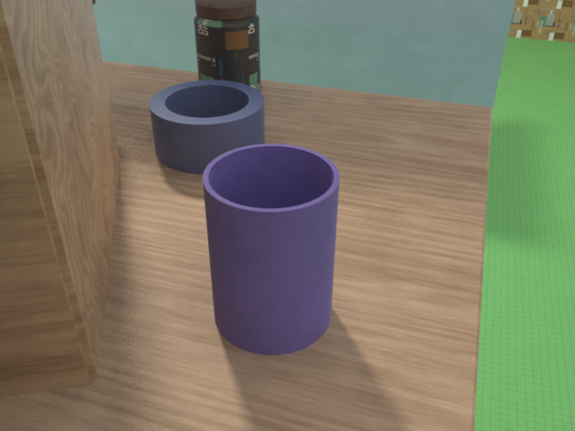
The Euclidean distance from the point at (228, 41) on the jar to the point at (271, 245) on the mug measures 357 millimeters.
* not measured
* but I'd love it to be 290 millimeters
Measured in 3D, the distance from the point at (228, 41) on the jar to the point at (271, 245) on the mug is 357 millimeters.
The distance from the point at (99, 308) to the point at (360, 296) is 164 millimeters.
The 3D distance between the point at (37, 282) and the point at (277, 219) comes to 118 millimeters.
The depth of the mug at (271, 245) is 299 millimeters.
